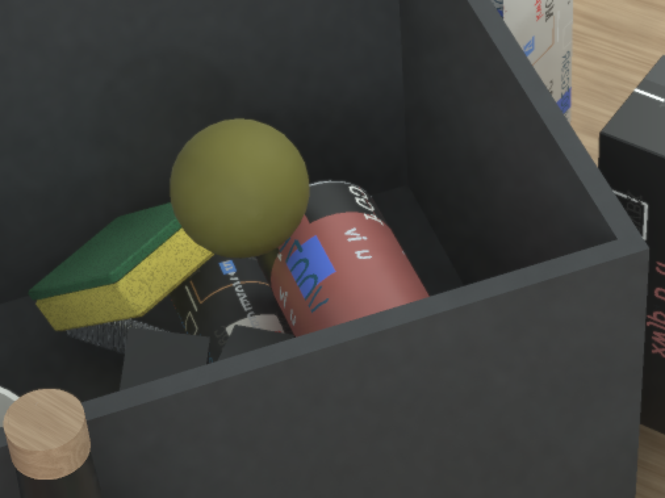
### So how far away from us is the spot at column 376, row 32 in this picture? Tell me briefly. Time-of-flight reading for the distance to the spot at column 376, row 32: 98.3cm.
The spot at column 376, row 32 sits 98.3cm from the camera.

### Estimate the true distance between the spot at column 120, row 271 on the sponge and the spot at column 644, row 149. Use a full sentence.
Taking depth into account, the spot at column 120, row 271 on the sponge and the spot at column 644, row 149 are 19.8cm apart.

